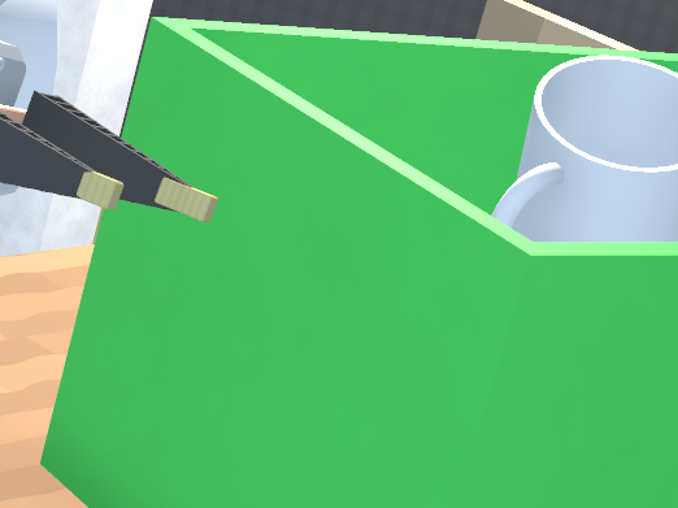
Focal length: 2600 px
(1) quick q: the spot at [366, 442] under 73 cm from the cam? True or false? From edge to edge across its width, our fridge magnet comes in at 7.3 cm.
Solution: false
